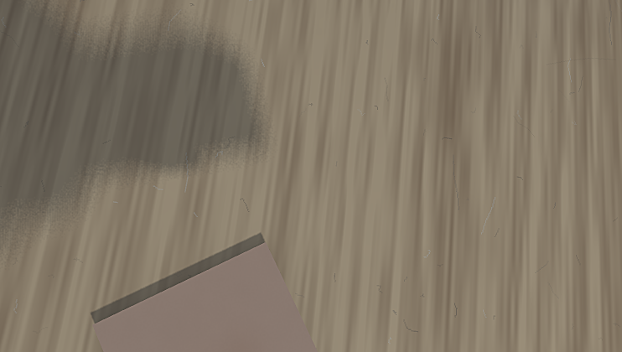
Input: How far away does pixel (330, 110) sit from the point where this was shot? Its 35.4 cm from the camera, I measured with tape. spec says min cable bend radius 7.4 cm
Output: 35.4 cm
